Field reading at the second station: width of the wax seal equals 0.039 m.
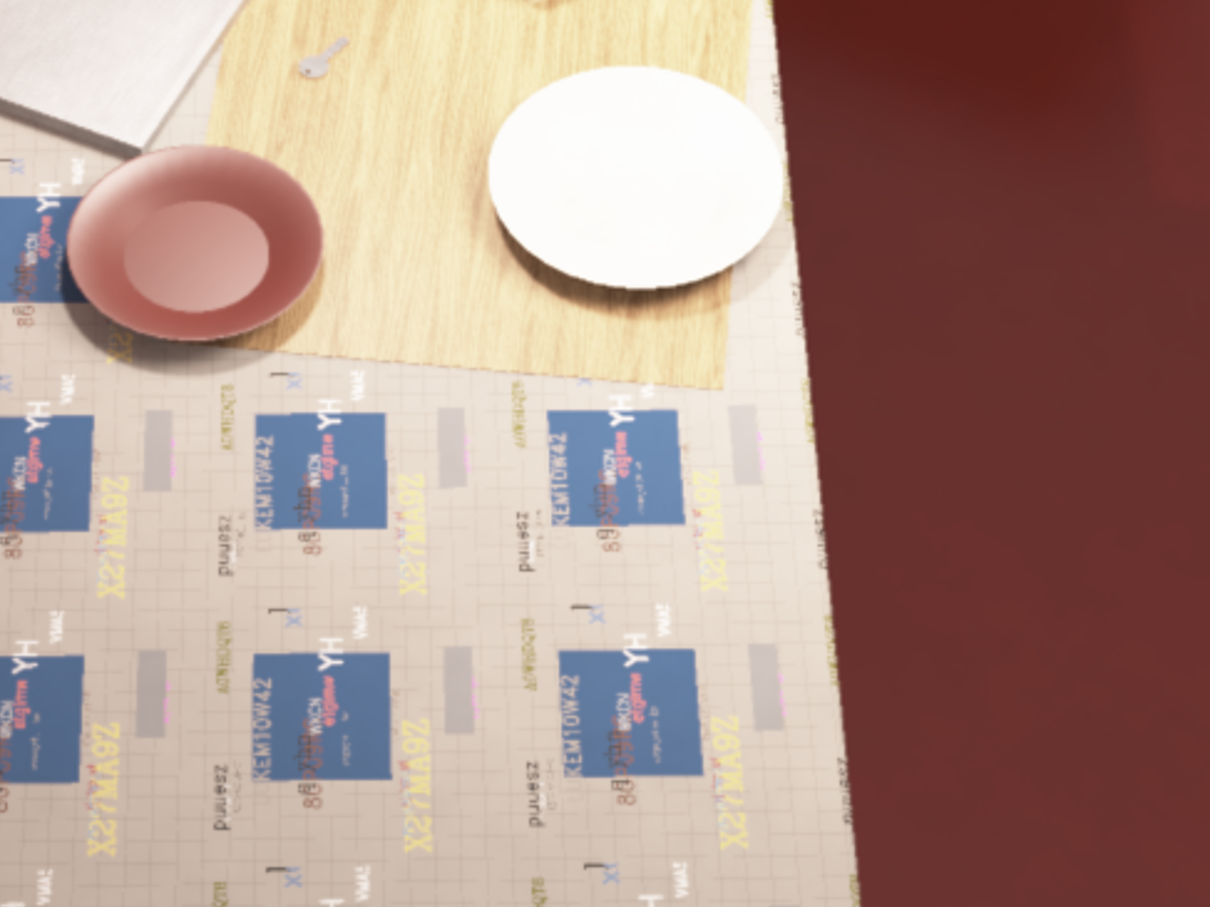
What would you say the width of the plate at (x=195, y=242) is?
0.18 m

